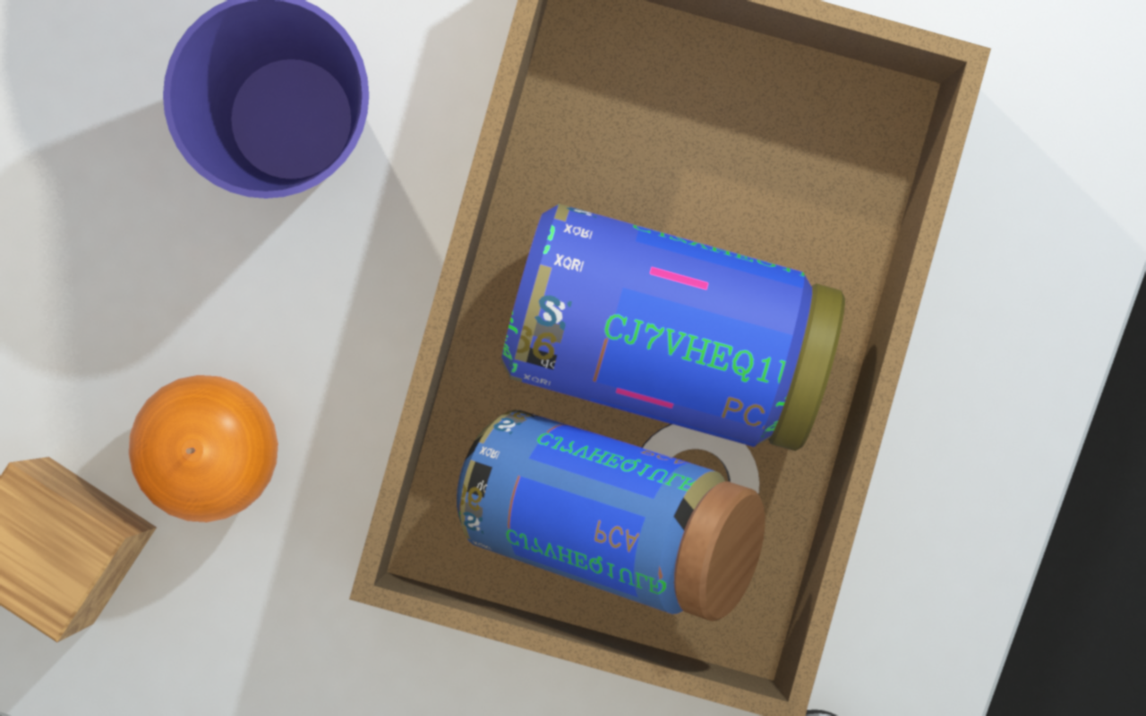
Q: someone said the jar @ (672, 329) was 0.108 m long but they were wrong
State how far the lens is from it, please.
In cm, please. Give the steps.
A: Actual span ≈ 13.6 cm
Endpoints: (519, 286), (829, 374)
Span in pixels = √((829 − 519)² + (374 − 286)²) = 322 px
Focal length ≈ 2330 px
Depth = focal length × actual span / span in pixels = 2330 × 13.6 / 322 = 98.4 cm
